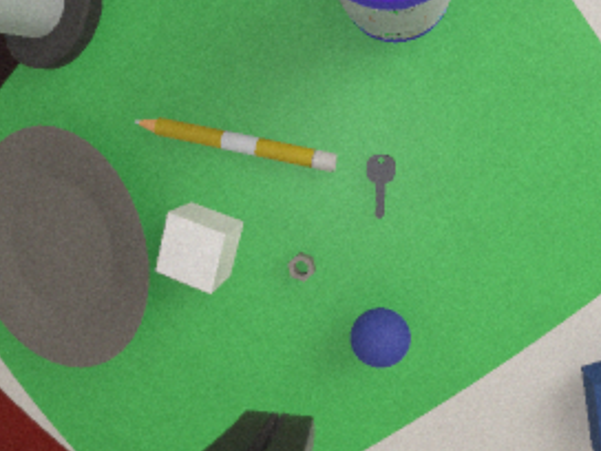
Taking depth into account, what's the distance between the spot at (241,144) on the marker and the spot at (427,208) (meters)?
0.127

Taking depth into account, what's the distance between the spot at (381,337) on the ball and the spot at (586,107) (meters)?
0.199

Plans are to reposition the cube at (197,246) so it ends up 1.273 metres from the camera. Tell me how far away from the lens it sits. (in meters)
0.319

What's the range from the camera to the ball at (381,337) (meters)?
0.31

